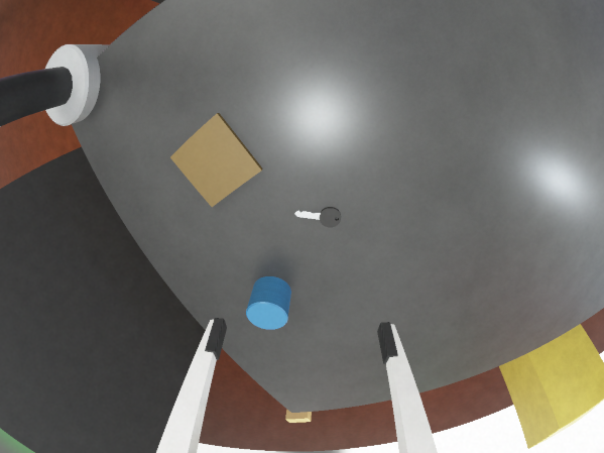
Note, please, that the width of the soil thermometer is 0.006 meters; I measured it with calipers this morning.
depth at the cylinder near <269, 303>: 0.25 meters.
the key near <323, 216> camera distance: 0.242 meters.
